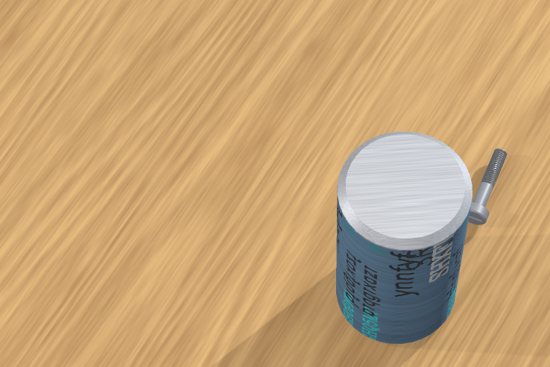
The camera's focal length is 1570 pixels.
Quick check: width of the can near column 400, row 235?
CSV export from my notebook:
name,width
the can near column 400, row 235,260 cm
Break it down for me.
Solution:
260 cm can't be right, so I'll go by the picture.
Distance ≈ 77.7 cm
Endpoints: (337, 236), (464, 238)
Size in pixels = √((464 - 337)² + (238 - 236)²) = 127 px
Actual size = distance × size in pixels / focal length = 77.7 × 127 / 1570 = 6.3 cm
